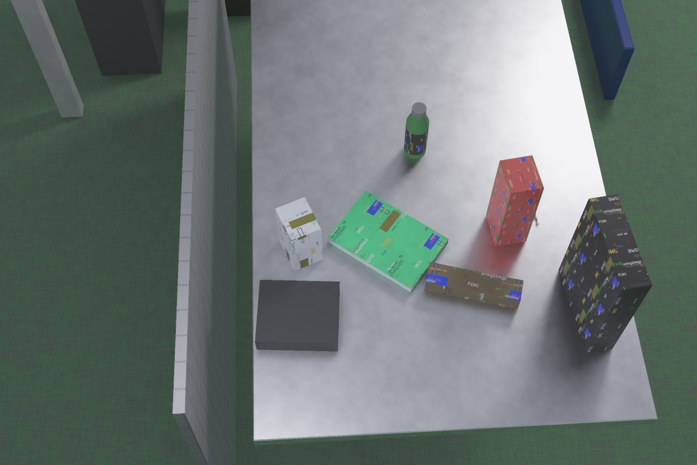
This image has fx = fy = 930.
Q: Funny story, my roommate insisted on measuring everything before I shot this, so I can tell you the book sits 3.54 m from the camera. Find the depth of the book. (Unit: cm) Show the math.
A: Distance from the camera = 354.0 cm, as given
No estimate is needed, so the answer is 354.0 cm.
